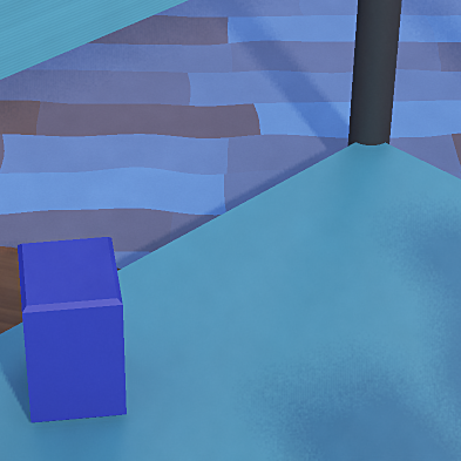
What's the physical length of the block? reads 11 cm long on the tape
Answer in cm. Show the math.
Real size = 11.0 cm, as given
Answer: 11.0 cm
